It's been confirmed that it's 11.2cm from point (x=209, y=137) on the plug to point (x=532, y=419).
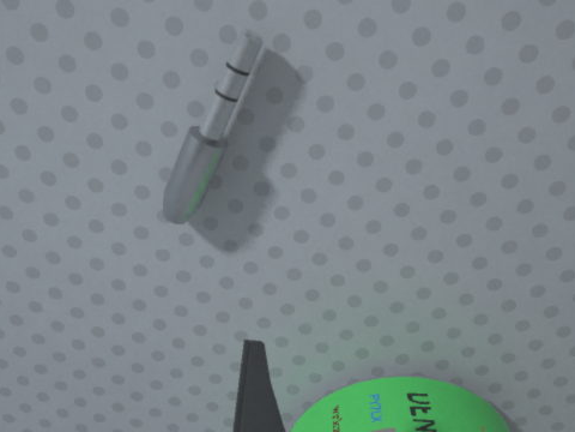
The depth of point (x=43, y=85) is 10.9cm.
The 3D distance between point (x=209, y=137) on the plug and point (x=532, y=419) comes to 11.2cm.
